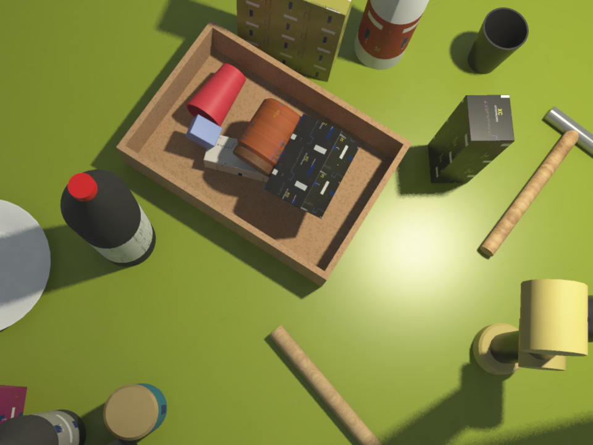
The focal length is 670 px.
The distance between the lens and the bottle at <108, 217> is 82 centimetres.
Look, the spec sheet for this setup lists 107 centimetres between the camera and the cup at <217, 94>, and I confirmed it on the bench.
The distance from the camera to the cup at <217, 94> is 107 centimetres.
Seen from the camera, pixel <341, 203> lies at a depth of 111 centimetres.
